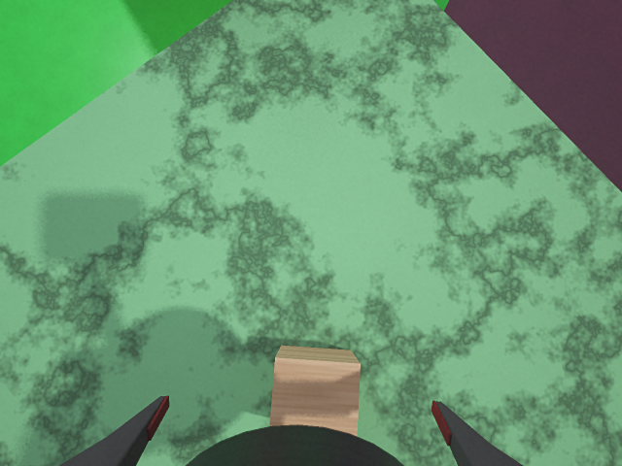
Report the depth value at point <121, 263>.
about 24.9 cm
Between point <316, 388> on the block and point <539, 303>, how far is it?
about 16.1 cm
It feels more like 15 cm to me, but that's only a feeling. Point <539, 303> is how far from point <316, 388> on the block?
about 16.1 cm
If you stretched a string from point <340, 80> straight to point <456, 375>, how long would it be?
about 21.7 cm
